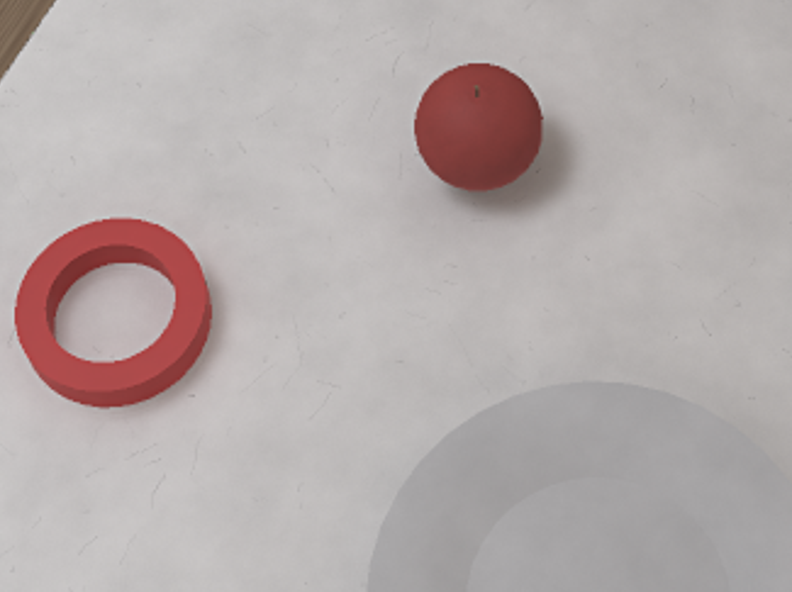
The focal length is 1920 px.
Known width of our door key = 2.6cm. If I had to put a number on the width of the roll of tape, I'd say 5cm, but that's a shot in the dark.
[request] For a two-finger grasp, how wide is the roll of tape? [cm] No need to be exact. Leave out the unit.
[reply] 11
